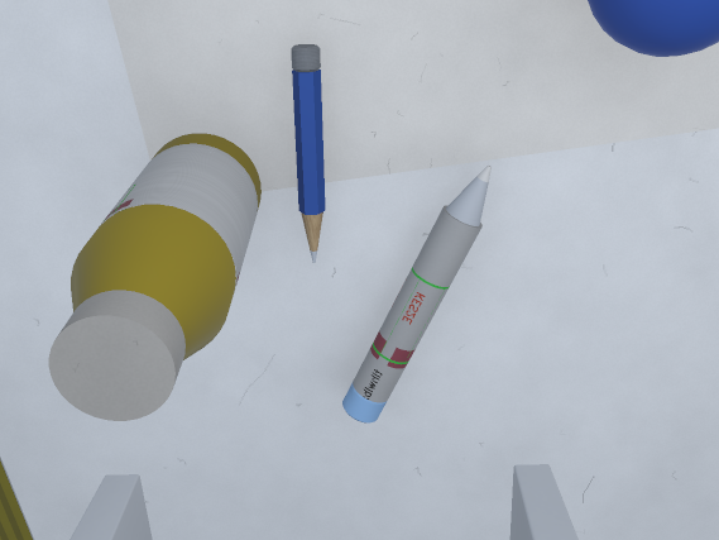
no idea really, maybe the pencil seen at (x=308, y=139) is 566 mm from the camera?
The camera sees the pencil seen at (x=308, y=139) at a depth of 285 mm.
